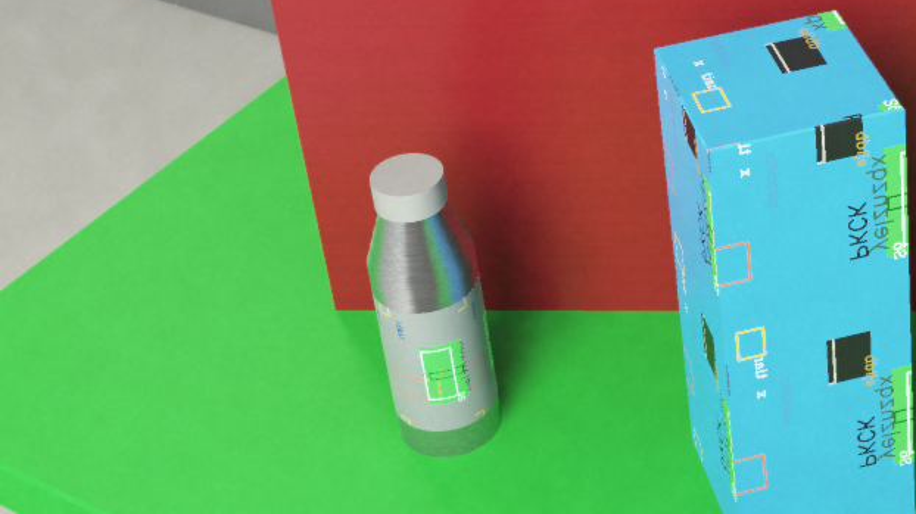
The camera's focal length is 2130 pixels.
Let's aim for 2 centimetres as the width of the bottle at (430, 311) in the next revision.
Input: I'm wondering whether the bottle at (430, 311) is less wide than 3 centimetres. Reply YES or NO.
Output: NO.
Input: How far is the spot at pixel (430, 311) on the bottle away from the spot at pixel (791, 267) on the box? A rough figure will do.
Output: 17 centimetres.
